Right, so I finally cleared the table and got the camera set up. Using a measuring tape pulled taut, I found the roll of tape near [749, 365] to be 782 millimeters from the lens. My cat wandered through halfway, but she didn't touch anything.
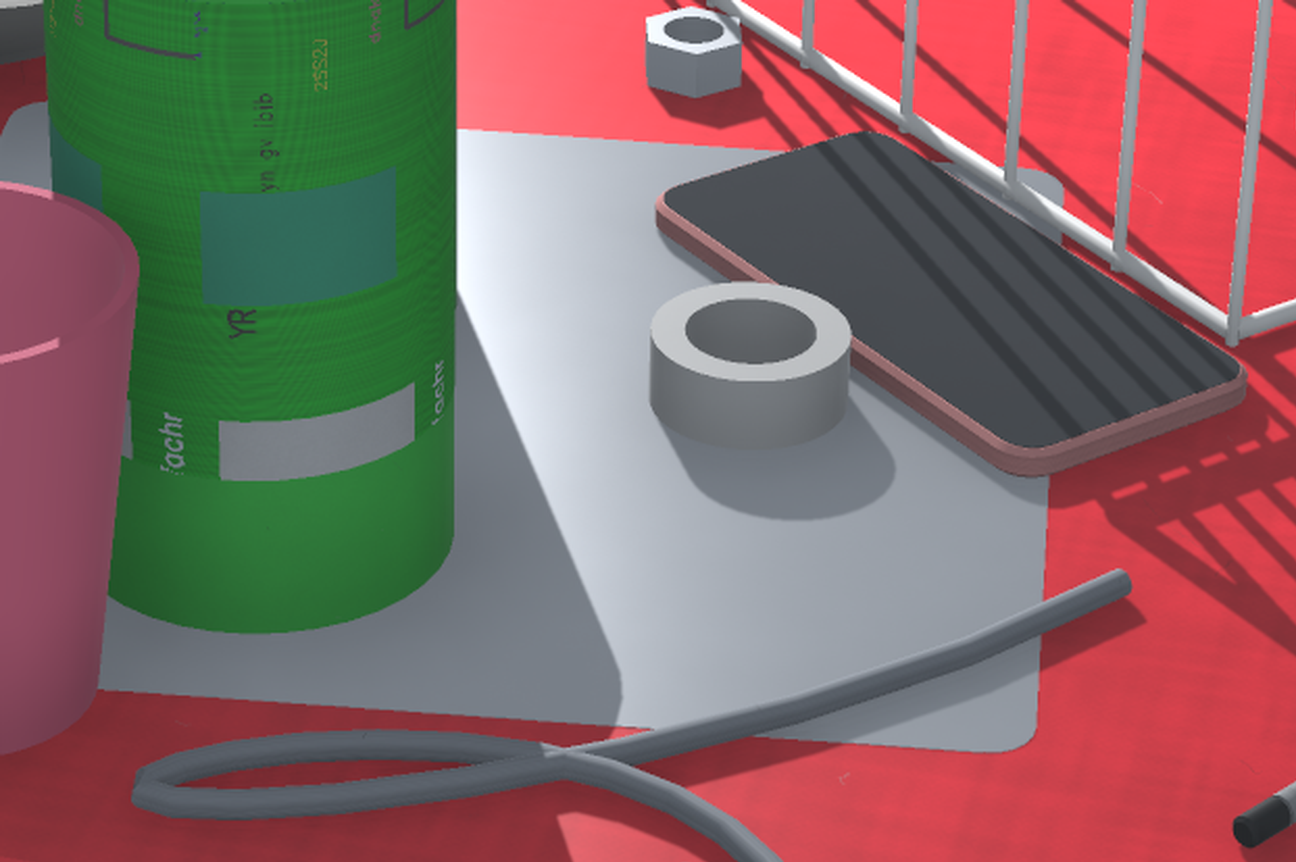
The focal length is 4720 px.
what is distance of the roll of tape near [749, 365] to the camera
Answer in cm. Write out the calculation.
Distance from the camera ~ 78.2 cm (given)
Answer: 78.2 cm
